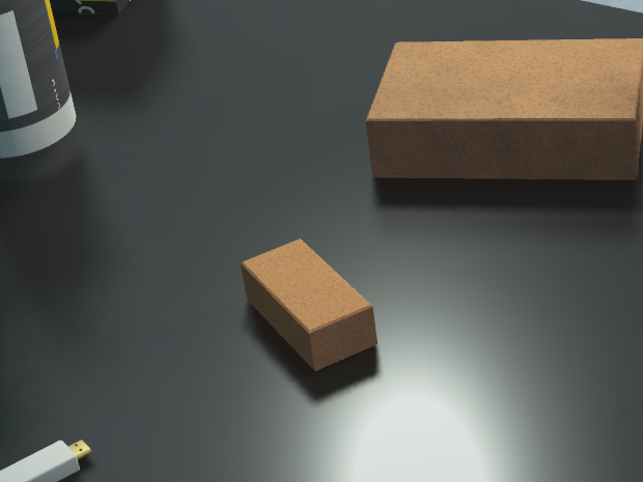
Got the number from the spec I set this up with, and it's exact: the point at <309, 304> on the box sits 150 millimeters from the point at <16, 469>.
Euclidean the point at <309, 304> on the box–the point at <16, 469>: 150 millimeters
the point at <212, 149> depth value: 913 millimeters
